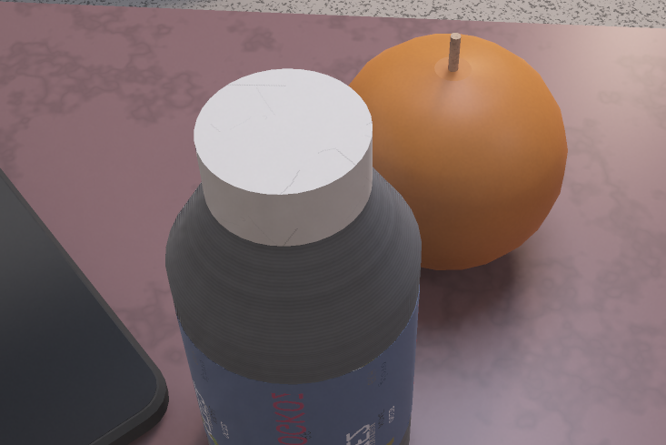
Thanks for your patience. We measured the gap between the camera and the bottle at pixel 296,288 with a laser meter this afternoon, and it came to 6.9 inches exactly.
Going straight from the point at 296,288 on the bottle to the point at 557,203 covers 5.6 inches.
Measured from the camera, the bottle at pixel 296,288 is 6.9 inches away.
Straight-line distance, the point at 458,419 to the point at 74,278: 4.3 inches.
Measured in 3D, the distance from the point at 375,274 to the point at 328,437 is 1.7 inches.
